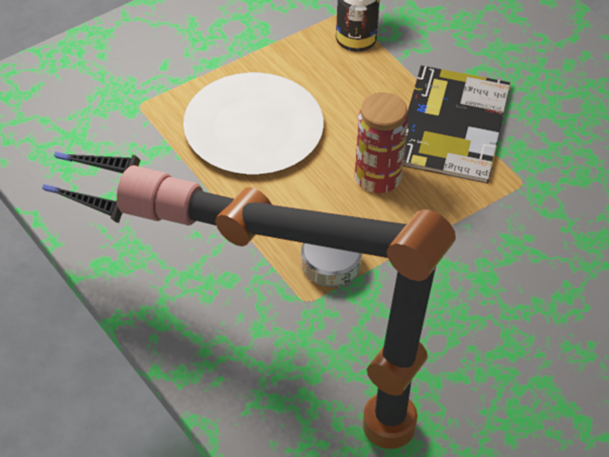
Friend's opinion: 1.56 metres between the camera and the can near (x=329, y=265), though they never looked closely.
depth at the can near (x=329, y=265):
1.84 metres
